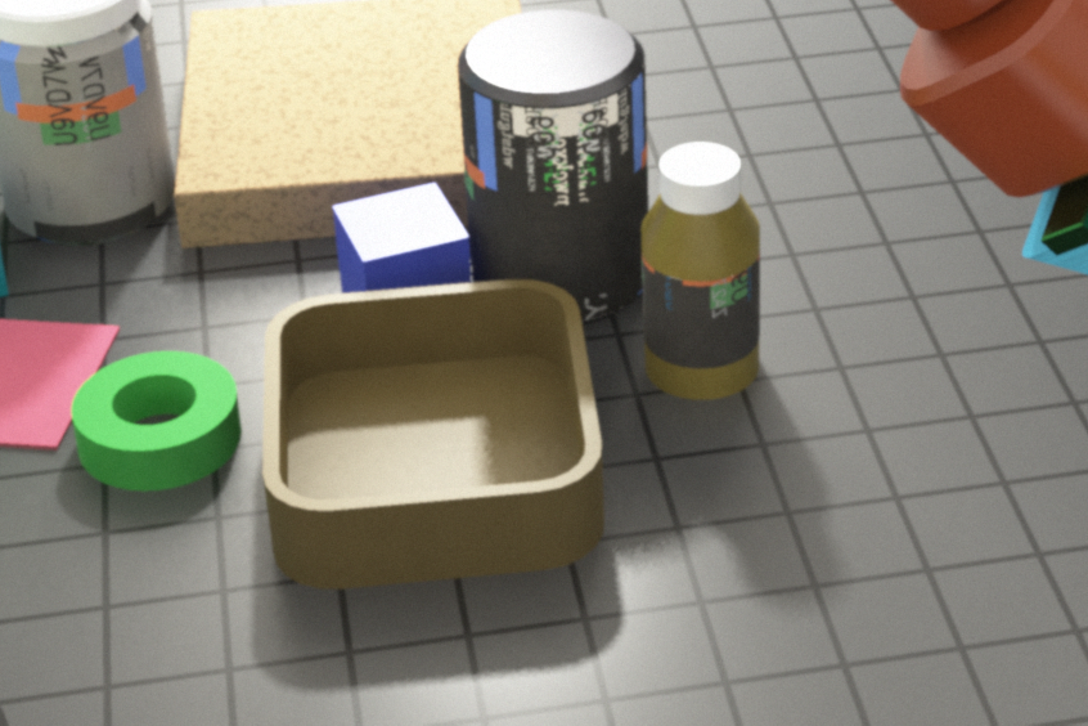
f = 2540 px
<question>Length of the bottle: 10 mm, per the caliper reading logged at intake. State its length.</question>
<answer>About 10.1 centimetres, going by the photo. Is 10 mm a typo?</answer>
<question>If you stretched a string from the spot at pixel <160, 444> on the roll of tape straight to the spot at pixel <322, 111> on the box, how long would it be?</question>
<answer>22.9 centimetres</answer>
